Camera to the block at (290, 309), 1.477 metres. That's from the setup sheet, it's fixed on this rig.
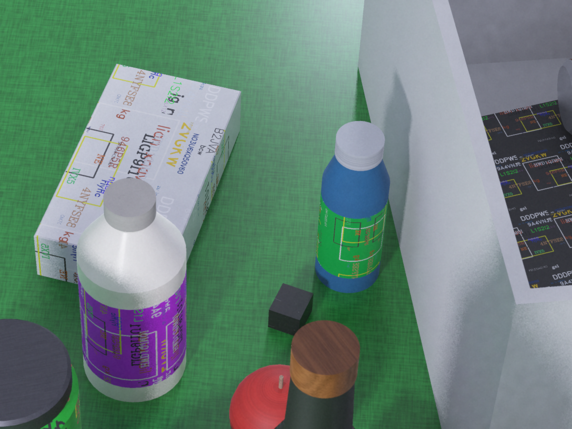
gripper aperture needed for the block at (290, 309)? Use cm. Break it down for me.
Depth = 147.7 cm (your figure)
Edge pixels: (272, 303), (309, 316)
Apparent size = √((309 − 272)² + (316 − 303)²) = 39 px
Focal length ≈ 1870 px
Actual size = depth × apparent size / focal length = 147.7 × 39 / 1870 = 3.1 cm
